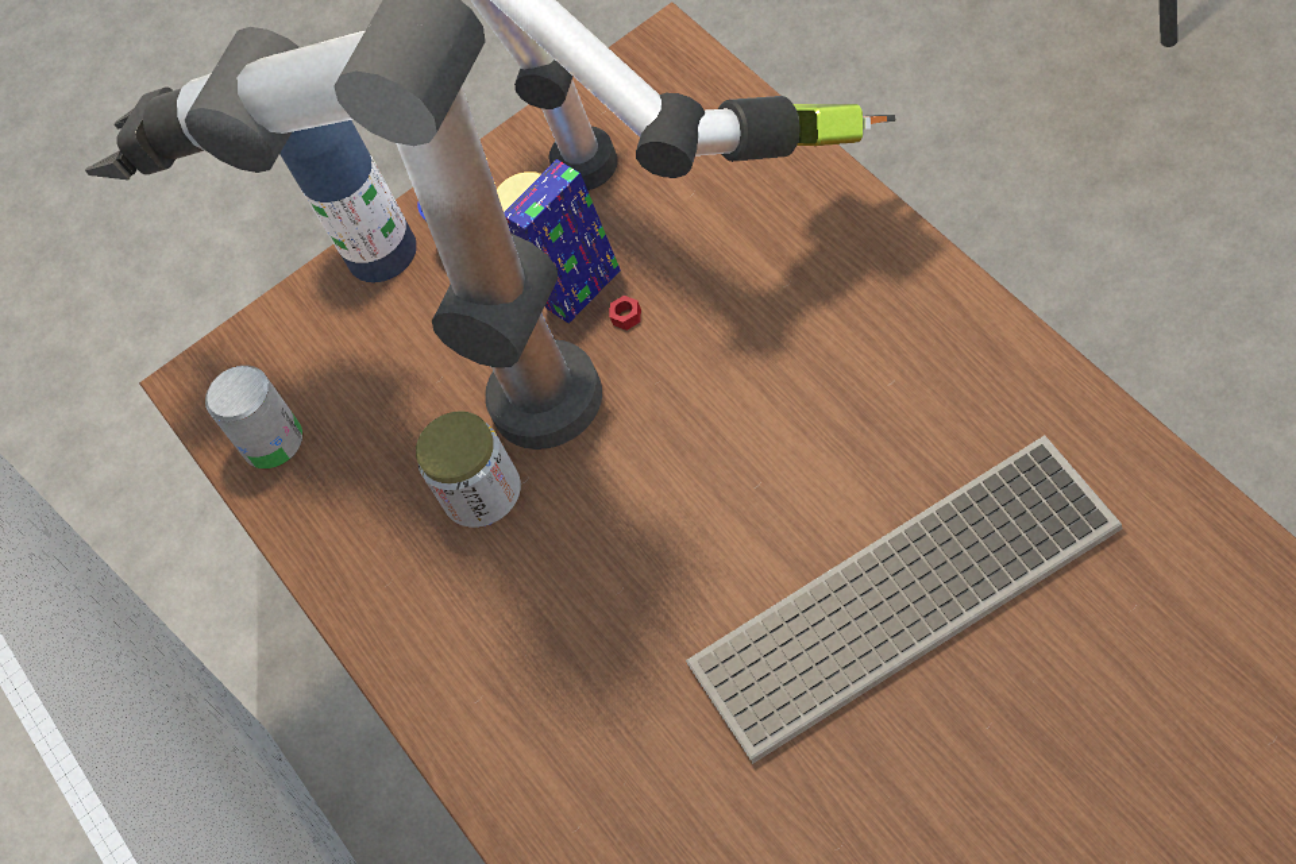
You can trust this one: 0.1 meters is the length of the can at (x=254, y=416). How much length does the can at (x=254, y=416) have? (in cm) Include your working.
Real size ≈ 10.0 cm, as given
Answer: 10.0 cm
